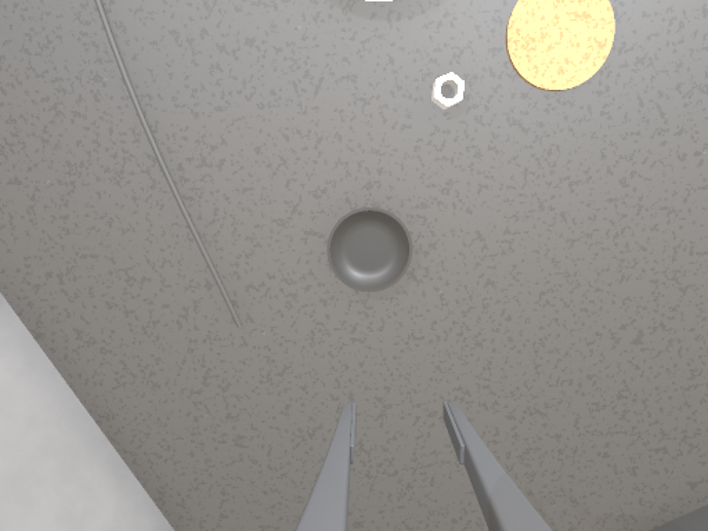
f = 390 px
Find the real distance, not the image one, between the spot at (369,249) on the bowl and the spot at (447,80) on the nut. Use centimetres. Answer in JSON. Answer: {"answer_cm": 16.9}
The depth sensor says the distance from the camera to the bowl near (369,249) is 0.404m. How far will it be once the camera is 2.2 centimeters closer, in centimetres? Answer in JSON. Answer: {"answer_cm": 38.2}
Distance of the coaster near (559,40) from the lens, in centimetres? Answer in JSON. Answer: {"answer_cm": 36.9}
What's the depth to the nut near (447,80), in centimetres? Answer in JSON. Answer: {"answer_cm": 37}
